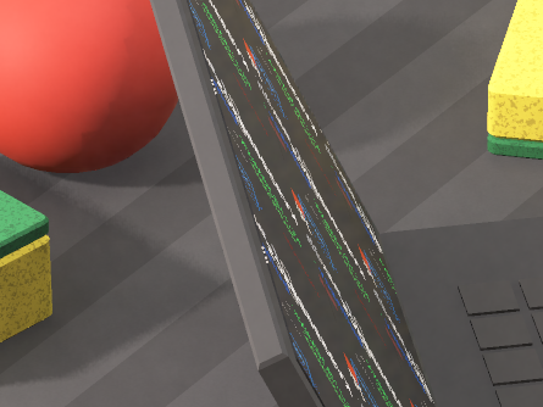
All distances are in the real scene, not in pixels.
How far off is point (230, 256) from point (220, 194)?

Straight line: 0.03 metres.

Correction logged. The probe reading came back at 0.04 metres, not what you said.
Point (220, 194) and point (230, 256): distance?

The answer is 0.04 metres.

